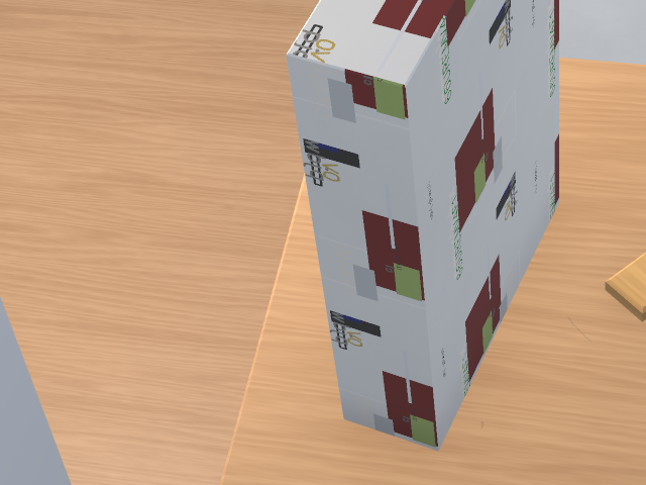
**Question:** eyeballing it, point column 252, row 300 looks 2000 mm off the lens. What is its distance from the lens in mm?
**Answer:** The distance from the camera to point column 252, row 300 is 2094 mm.

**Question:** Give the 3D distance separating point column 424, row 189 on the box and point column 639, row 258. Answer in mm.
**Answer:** A string stretched from point column 424, row 189 on the box to point column 639, row 258 would measure 253 mm.

